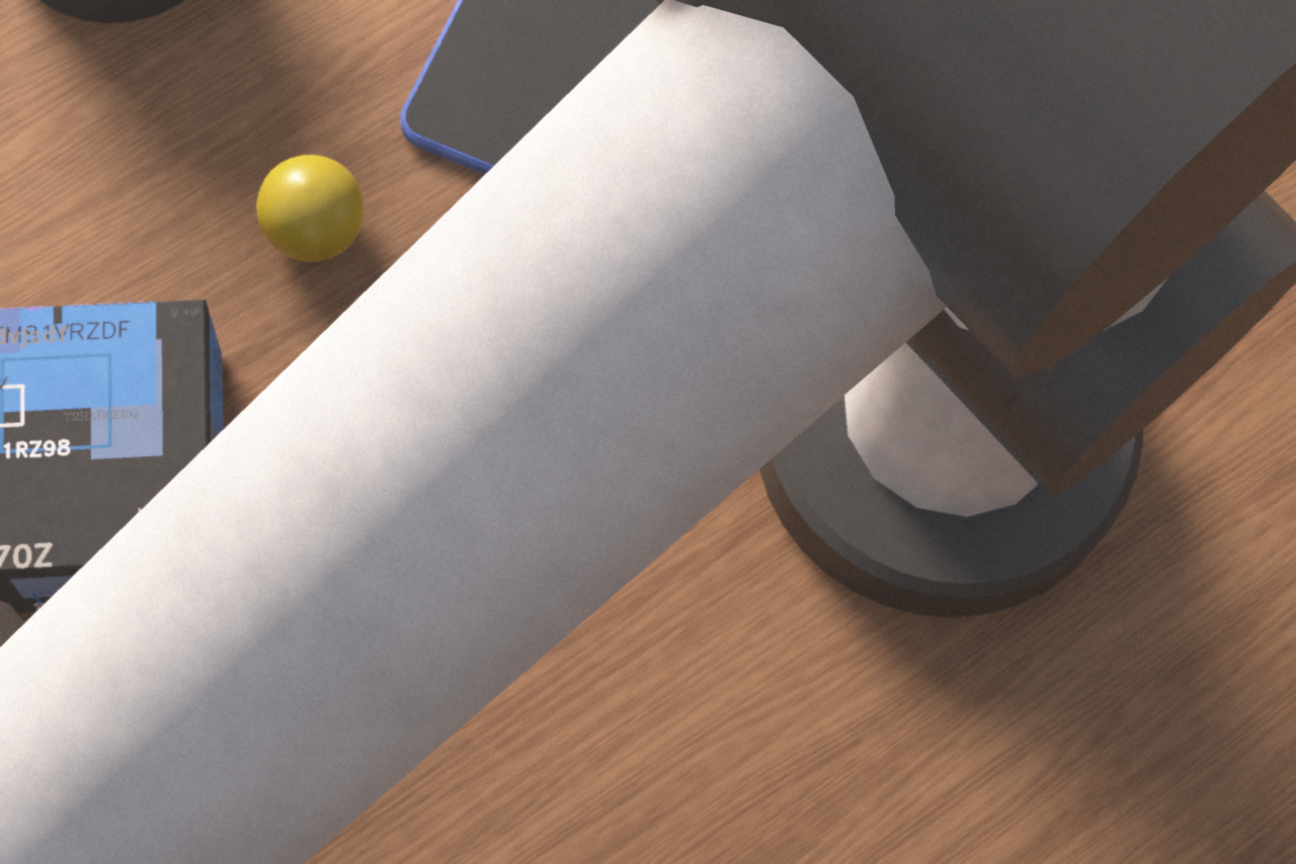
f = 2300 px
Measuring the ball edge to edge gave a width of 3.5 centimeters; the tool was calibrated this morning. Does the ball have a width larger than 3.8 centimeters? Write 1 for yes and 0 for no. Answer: 0
